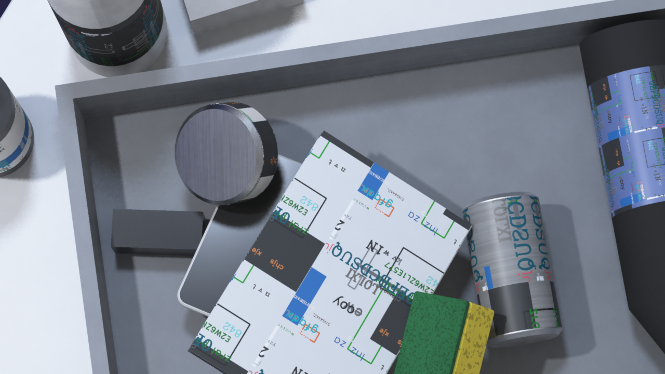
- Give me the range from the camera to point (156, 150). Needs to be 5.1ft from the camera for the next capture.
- 5.8ft.
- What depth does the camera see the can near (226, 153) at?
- 5.5ft.
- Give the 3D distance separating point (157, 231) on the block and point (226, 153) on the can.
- 0.3ft.
